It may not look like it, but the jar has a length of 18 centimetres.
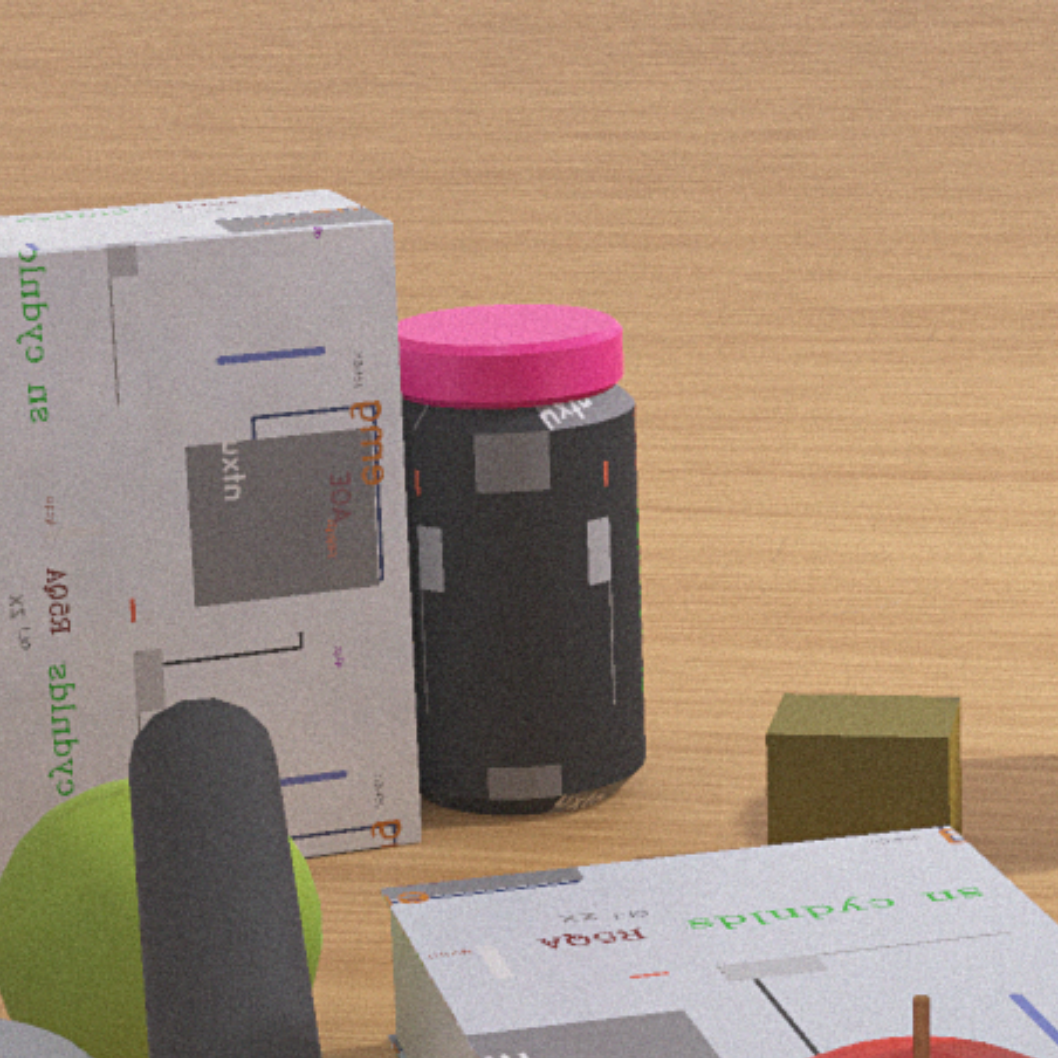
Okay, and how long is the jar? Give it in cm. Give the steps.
True size ≈ 18.0 cm (as stated)
There's nothing to calculate: the length is 18.0 cm.
